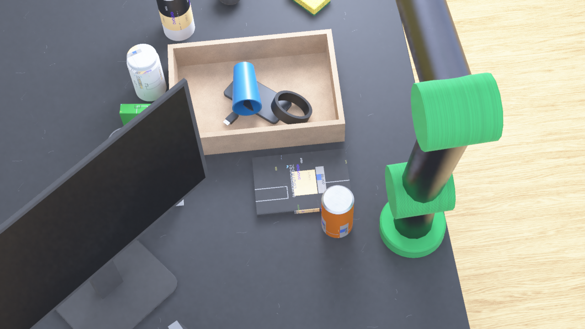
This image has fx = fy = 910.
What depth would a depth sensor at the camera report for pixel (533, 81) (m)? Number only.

2.89

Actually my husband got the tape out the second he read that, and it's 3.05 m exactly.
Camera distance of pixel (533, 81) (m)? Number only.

3.05

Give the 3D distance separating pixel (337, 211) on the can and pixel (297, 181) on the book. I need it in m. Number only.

0.2

